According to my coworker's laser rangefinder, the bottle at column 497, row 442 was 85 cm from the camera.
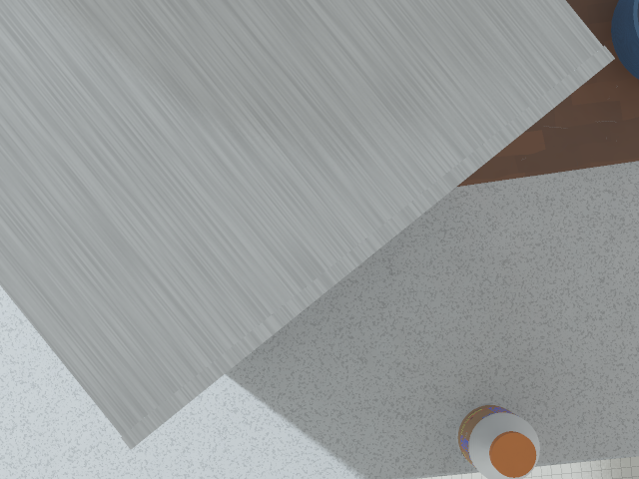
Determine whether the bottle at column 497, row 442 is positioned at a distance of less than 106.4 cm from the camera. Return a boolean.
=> true
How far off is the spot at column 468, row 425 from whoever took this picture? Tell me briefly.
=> 91.4 cm.
